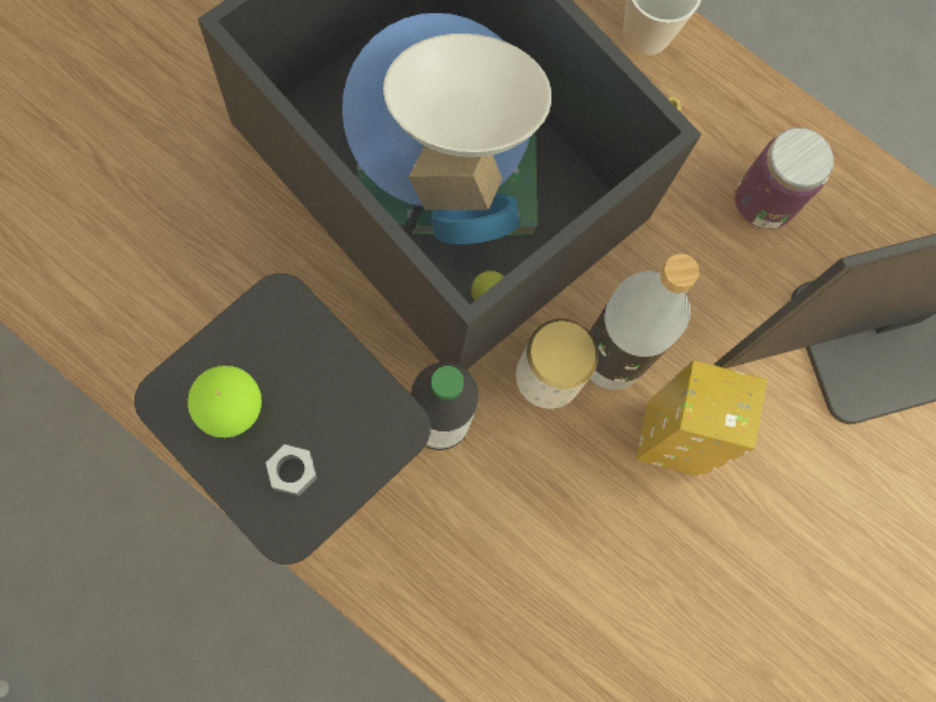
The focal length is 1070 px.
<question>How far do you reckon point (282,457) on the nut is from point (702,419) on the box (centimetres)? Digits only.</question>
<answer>38.7</answer>
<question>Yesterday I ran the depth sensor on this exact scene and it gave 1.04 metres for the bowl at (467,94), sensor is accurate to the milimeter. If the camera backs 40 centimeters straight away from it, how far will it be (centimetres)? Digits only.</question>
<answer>144</answer>
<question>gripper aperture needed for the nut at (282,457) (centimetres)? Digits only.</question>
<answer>3.9</answer>
